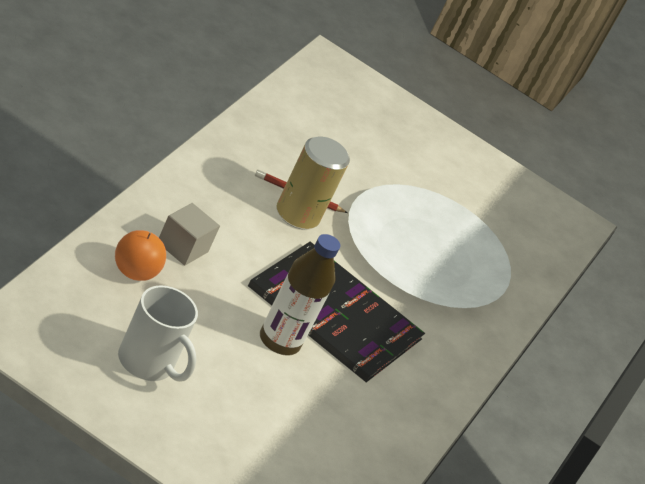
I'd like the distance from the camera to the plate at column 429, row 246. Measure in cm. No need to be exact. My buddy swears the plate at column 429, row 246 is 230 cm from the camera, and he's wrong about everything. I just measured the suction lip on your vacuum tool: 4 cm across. Maybe 280 cm.
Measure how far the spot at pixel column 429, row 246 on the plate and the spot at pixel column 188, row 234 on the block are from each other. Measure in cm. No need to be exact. My estimate is 41 cm.
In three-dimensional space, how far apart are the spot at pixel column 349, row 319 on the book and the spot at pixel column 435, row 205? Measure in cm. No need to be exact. Just about 33 cm.
